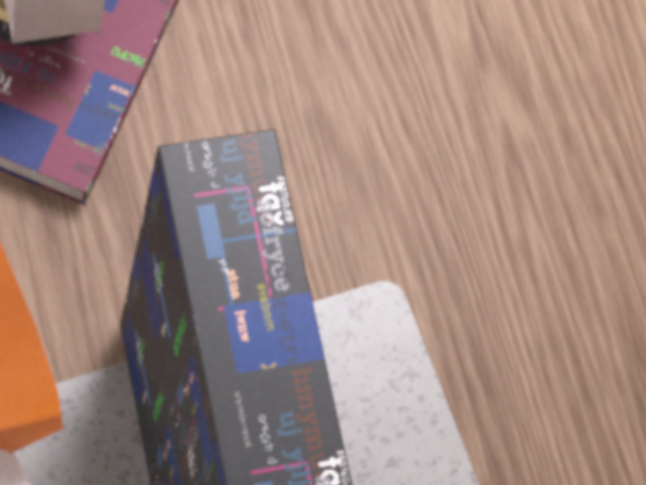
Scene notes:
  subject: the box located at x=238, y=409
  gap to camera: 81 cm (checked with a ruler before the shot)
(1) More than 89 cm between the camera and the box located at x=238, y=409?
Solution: No.
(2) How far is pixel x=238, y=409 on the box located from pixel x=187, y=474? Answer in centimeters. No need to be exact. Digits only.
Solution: 10
